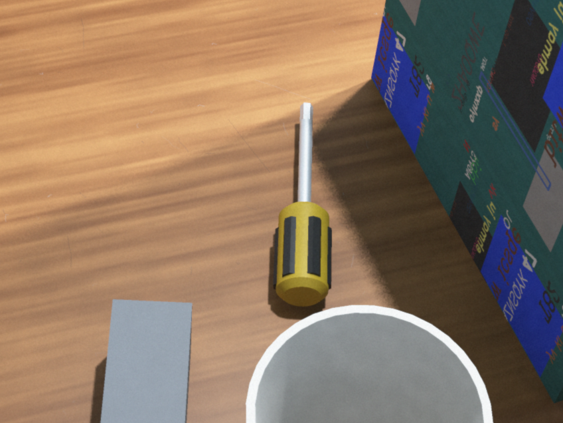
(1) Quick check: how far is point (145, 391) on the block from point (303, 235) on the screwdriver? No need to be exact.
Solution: 11 cm
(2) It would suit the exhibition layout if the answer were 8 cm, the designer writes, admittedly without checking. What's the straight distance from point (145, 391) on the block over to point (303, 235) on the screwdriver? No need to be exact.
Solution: 11 cm
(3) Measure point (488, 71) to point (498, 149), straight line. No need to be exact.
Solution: 3 cm
